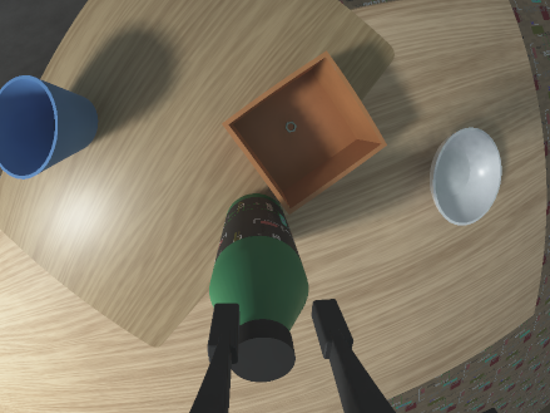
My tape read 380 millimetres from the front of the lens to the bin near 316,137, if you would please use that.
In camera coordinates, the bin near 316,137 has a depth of 380 millimetres.
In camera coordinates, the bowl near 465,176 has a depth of 413 millimetres.
